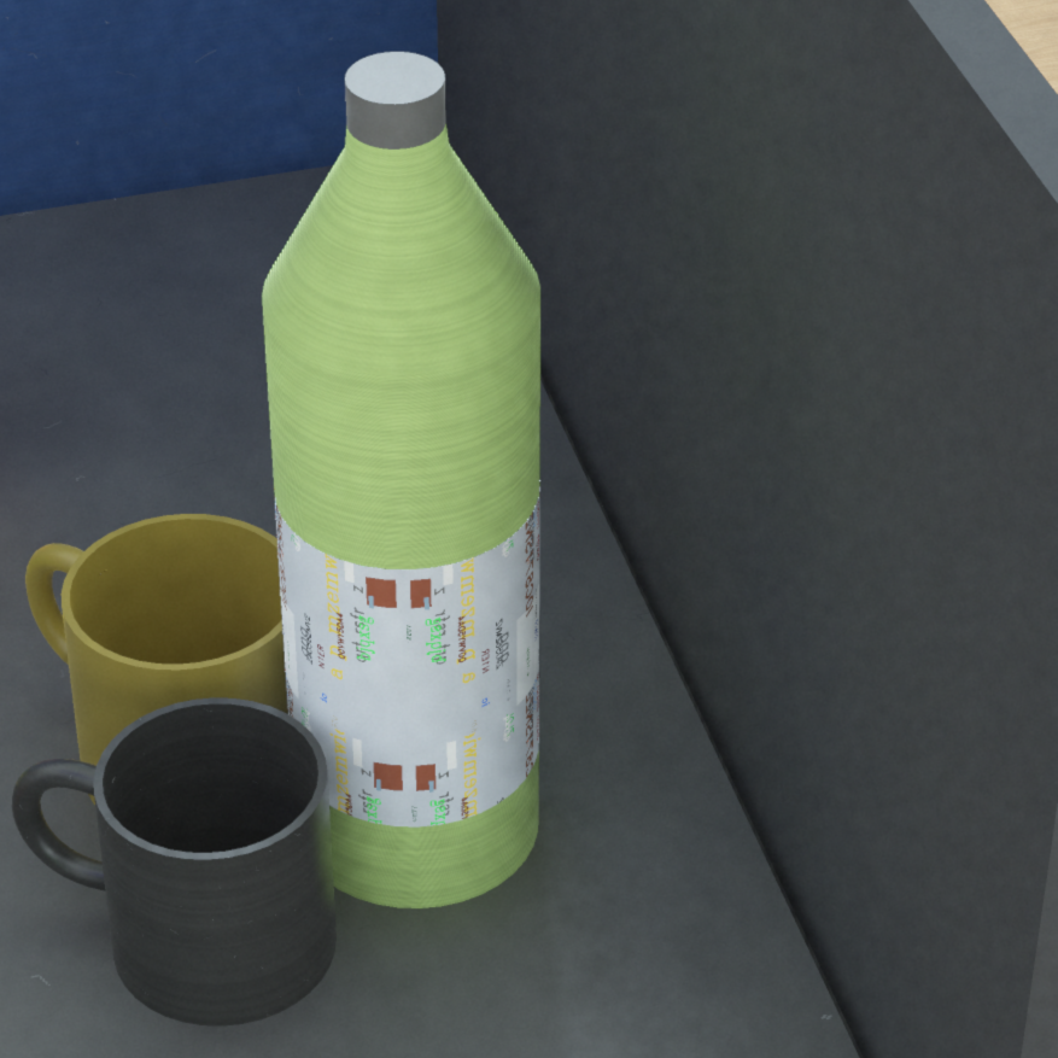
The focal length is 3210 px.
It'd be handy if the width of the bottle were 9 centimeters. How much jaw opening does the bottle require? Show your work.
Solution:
Distance from the camera ≈ 104.2 cm
Edges: (274, 480), (539, 480)
Apparent size = 539 - 274 = 265 px
True size = distance from the camera * apparent size / focal length = 104.2 * 265 / 3210 = 8.6 cm
